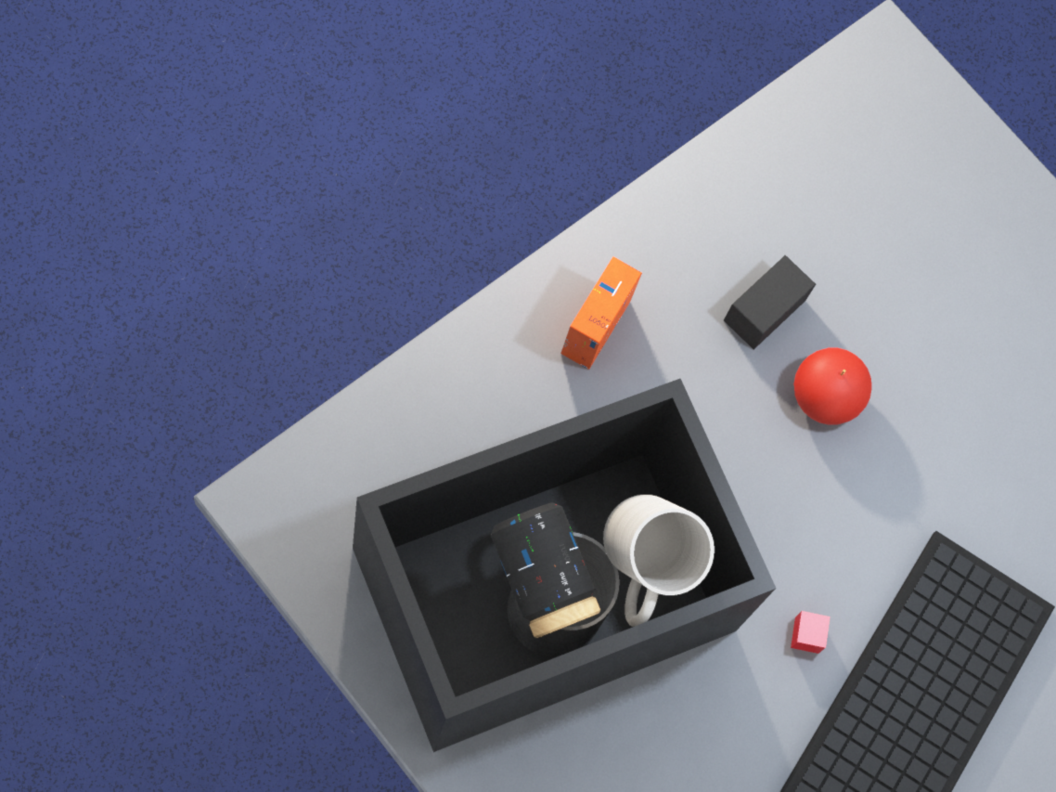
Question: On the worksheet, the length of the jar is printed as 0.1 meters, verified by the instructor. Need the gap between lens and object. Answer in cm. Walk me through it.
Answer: Physical size = 10.0 cm (as stated)
Endpoints: (522, 512), (568, 625)
Size in the image = sqrt((568 - 522)^2 + (625 - 512)^2) = 122 px
Focal length: about 2030 px
Distance = focal length * physical size / size in the image = 2030 * 10.0 / 122 = 166.4 cm
